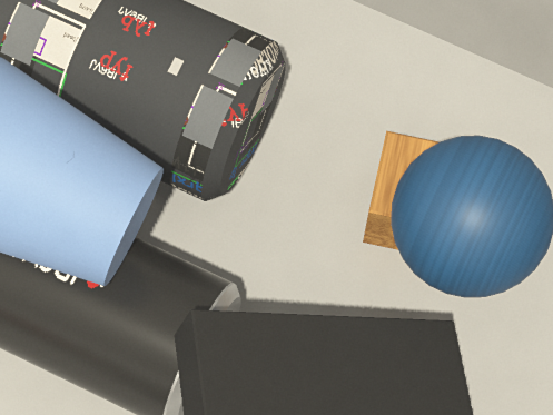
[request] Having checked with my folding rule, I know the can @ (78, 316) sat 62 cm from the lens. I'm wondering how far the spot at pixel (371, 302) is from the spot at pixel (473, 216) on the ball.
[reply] About 9.3 cm.
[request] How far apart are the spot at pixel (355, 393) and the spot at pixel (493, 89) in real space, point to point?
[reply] About 17.1 cm.
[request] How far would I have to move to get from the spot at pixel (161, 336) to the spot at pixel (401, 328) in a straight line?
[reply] About 8.4 cm.
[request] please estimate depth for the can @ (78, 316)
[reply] 62 cm.
